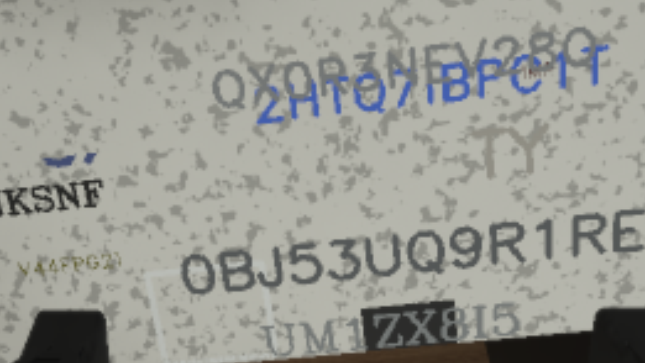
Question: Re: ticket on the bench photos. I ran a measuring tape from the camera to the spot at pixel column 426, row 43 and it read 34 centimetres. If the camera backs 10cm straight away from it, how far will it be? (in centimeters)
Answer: 44cm.

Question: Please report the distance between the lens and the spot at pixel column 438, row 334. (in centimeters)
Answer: 38.1cm.

